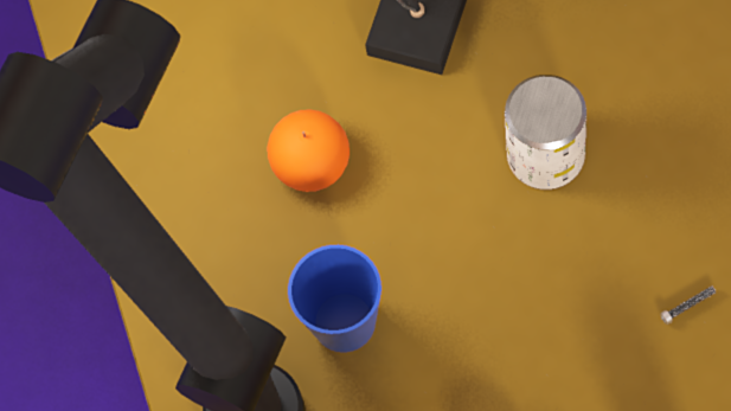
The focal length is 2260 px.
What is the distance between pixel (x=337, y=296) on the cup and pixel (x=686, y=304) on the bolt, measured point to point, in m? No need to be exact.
It comes to 0.3m.
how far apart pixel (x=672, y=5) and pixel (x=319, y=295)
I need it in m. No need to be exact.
0.5m or so.
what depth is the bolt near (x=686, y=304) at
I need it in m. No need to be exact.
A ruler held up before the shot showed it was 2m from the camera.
The camera is 2m from the bolt near (x=686, y=304).
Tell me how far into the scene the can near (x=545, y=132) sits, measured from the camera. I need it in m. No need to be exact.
2m.
